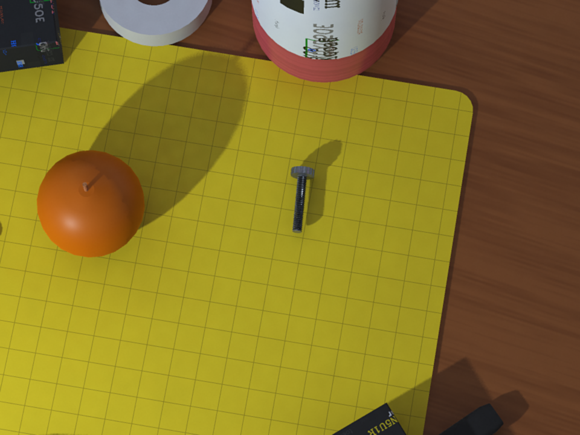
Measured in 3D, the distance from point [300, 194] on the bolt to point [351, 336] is 0.09 m.
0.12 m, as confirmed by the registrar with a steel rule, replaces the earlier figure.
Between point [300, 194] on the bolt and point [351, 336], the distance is 0.12 m.
